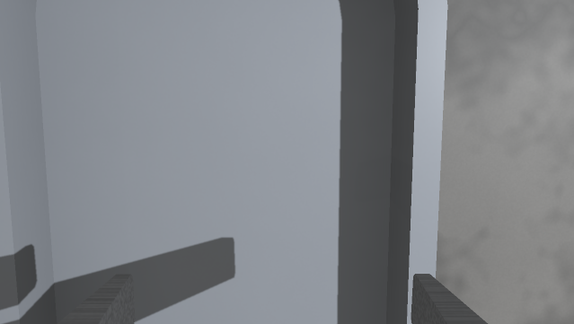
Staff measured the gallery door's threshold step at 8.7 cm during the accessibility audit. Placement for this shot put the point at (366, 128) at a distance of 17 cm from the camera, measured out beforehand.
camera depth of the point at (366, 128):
17 cm
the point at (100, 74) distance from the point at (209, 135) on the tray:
3.9 cm
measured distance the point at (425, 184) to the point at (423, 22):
4.5 cm
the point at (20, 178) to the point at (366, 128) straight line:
10.6 cm
